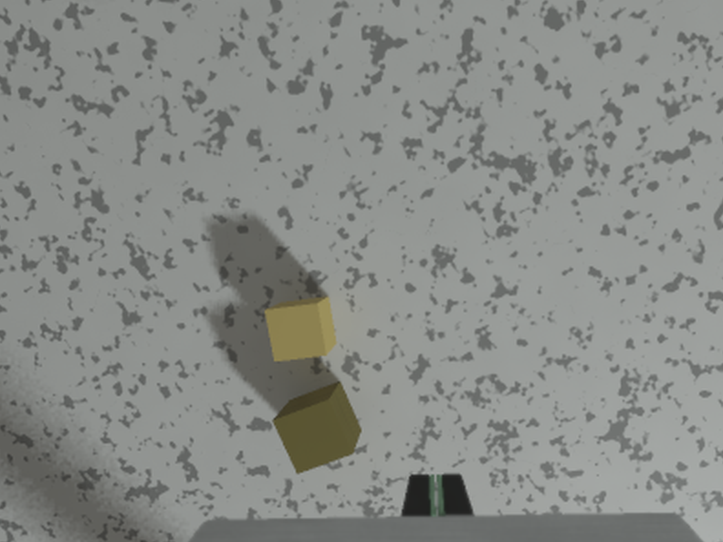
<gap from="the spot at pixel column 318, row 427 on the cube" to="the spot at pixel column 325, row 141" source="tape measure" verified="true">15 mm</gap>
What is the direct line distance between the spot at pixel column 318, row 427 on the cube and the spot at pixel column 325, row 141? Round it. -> It looks closer to 15 cm, so I'd double-check that 15 mm.
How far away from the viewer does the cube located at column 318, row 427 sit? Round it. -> 26 cm
